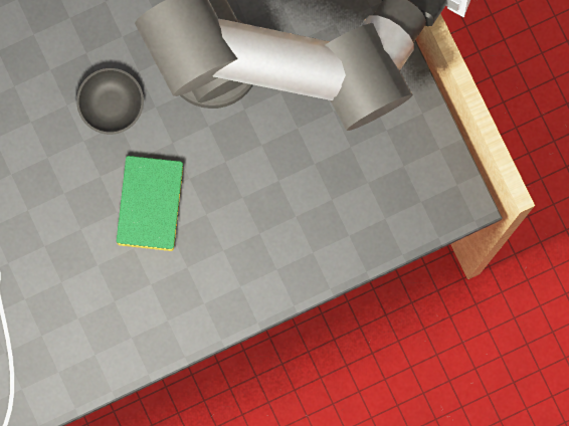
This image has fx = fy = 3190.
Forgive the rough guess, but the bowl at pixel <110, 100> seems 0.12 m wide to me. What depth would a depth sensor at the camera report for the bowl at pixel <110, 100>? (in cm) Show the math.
True size: about 8.5 cm
Opposite edges: (76, 101), (143, 101)
Size in the image = 143 - 76 = 67 px
Depth = focal length * true size / size in the image = 3190 * 8.5 / 67 = 404.7 cm
